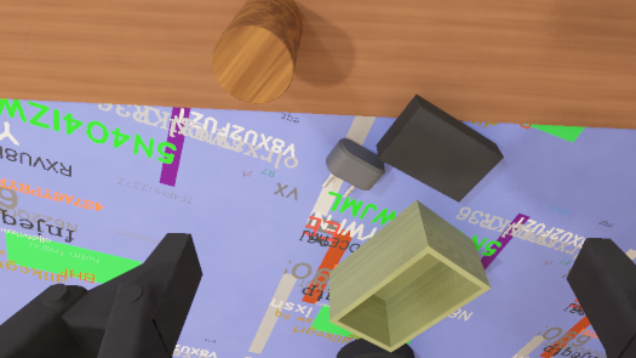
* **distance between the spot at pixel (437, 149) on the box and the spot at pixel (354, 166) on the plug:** 5.9 cm
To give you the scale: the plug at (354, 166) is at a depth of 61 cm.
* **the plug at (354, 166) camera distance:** 61 cm
